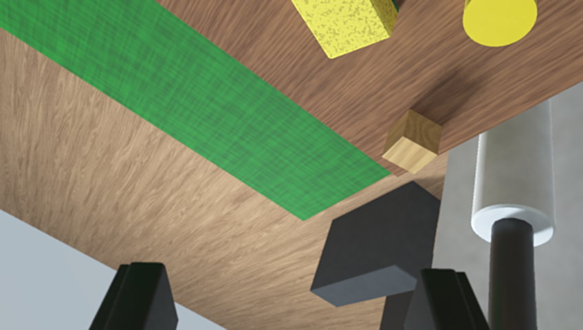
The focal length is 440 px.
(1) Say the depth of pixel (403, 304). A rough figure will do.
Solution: 2.2m
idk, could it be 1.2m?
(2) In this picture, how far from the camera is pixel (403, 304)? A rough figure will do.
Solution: 2.2m
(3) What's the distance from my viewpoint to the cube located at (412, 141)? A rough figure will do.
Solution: 0.43m
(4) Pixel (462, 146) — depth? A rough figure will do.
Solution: 0.98m
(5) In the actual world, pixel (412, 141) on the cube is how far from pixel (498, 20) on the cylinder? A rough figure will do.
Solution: 0.15m
